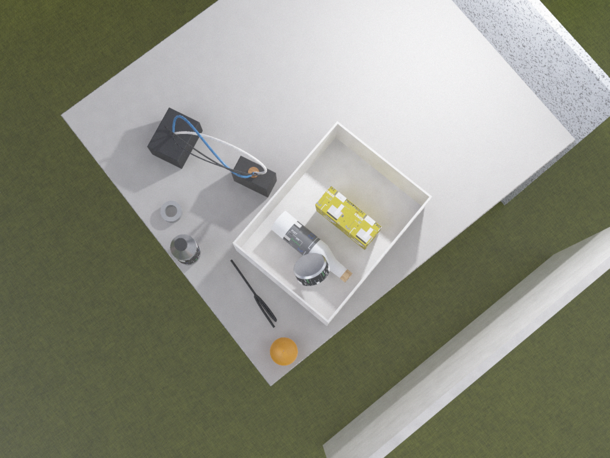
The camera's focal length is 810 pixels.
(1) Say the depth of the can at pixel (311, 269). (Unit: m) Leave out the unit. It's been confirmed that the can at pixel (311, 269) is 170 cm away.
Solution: 1.7
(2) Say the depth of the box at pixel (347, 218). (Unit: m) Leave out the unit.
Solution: 1.72
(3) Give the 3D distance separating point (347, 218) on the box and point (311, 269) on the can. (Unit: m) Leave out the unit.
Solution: 0.14
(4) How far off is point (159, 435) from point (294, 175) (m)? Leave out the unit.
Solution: 1.06
